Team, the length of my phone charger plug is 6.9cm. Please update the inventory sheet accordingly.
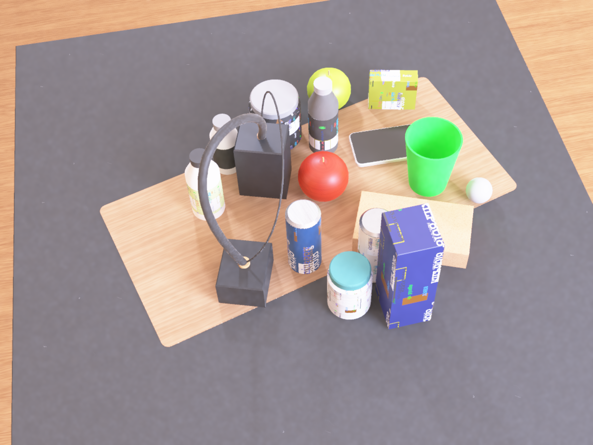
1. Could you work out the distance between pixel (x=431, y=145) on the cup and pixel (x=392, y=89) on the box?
14.4cm.
